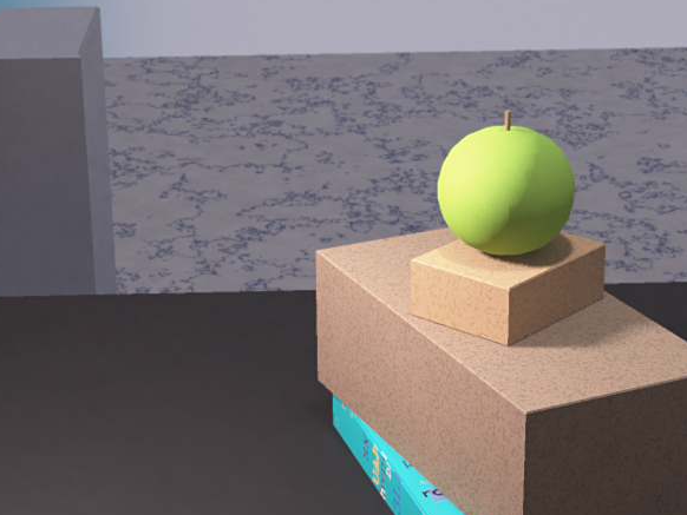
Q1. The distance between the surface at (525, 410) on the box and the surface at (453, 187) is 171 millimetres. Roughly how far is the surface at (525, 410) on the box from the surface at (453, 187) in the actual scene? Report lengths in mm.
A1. 171 millimetres

